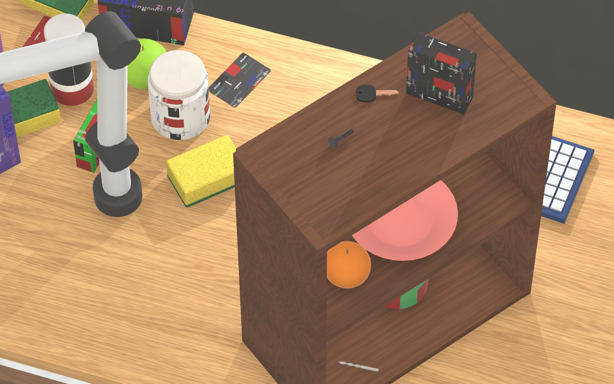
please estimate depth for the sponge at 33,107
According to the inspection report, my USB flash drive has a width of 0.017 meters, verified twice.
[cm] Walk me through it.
Real size: about 6.5 cm
Endpoints: (12, 114), (55, 99)
Apparent size = sqrt((55 - 12)^2 + (114 - 99)^2) = 46 px
Focal length: about 2530 px
Distance from the camera = focal length * real size / apparent size = 2530 * 6.5 / 46 = 357.5 cm
